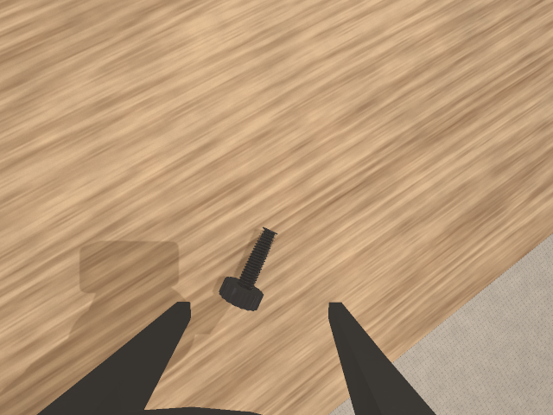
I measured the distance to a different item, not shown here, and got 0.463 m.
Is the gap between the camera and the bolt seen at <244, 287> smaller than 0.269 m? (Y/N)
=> Y
